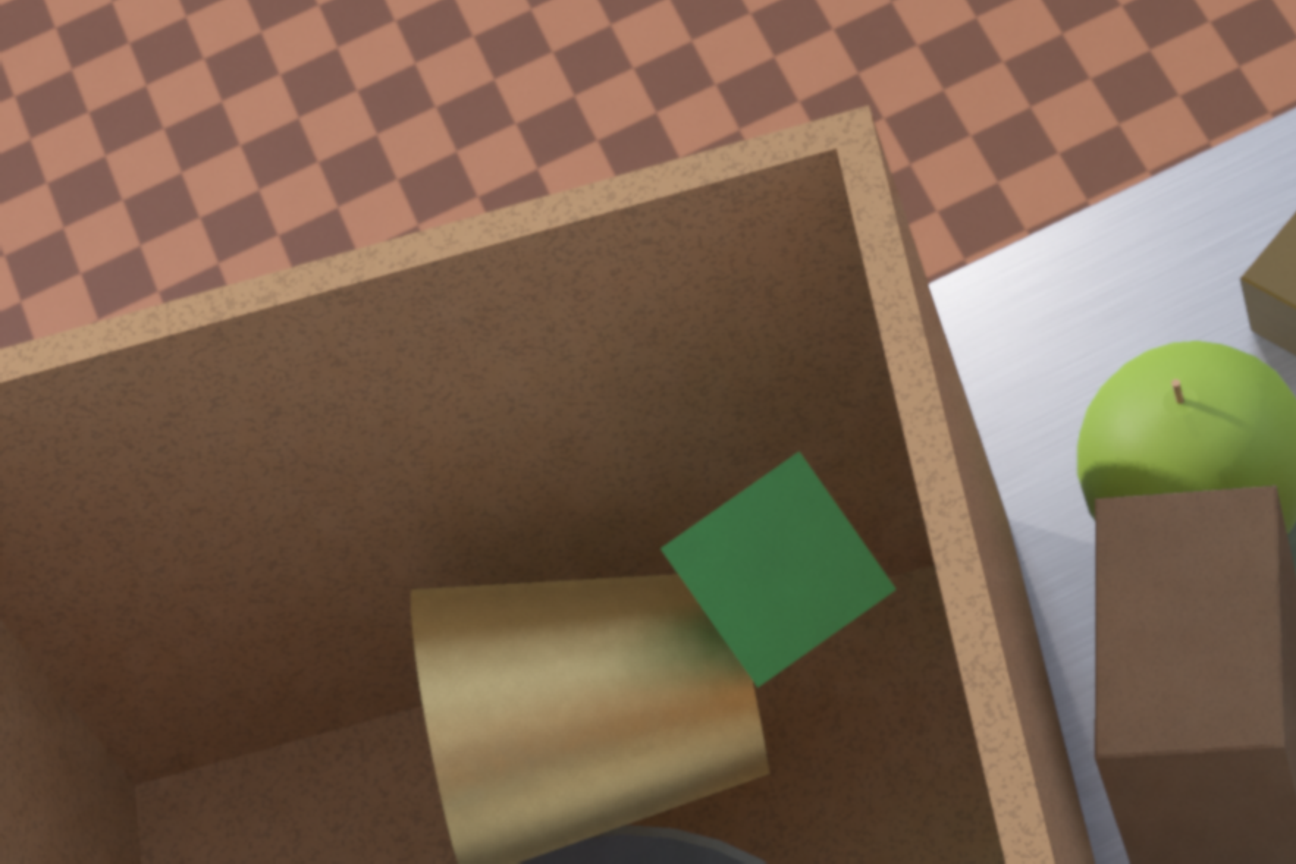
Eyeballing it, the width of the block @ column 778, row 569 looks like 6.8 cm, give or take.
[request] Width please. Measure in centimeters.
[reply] ~4.5 cm
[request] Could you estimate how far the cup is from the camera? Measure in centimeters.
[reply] ~102.9 cm
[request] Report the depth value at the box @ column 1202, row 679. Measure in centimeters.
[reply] ~102.4 cm
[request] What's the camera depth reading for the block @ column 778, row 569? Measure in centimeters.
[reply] ~99.8 cm
